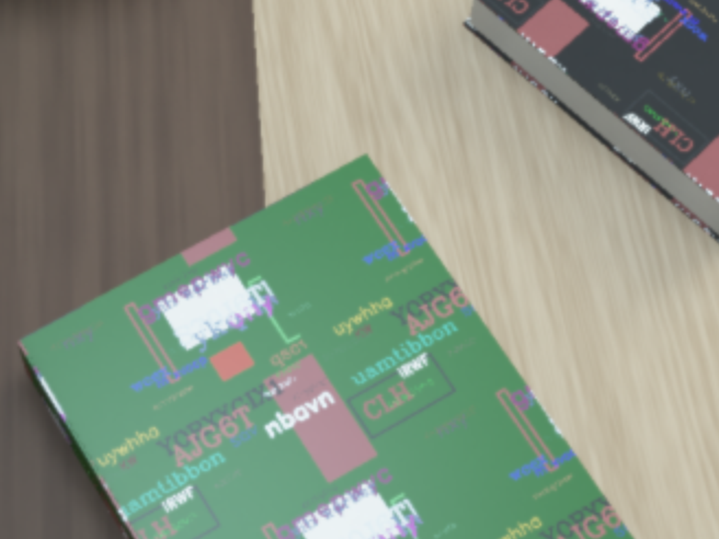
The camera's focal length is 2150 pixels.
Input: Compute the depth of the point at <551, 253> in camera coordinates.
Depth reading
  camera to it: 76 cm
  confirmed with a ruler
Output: 76 cm
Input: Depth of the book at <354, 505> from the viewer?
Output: about 69 cm
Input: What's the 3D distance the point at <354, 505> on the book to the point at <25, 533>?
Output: about 11.2 cm
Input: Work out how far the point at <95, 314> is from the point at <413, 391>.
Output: about 10.8 cm
